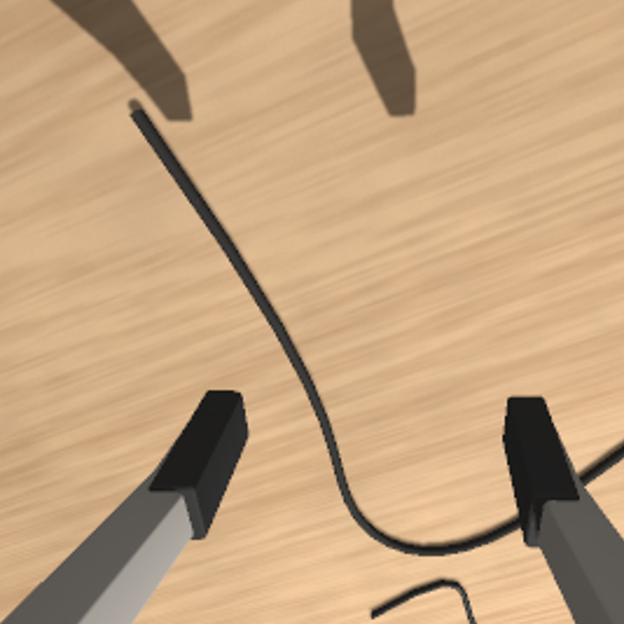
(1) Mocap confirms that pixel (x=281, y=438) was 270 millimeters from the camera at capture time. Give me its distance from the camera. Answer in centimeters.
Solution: 27 cm
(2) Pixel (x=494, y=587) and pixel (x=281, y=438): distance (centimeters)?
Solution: 18 cm
